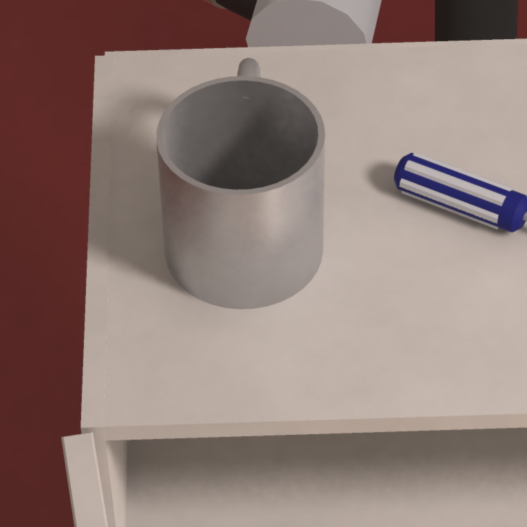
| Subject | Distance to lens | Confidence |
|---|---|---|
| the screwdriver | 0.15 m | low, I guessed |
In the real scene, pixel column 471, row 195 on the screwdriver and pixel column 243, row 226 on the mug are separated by 0.13 m, point to point.
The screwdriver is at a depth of 0.92 m.
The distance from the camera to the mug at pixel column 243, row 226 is 0.85 m.
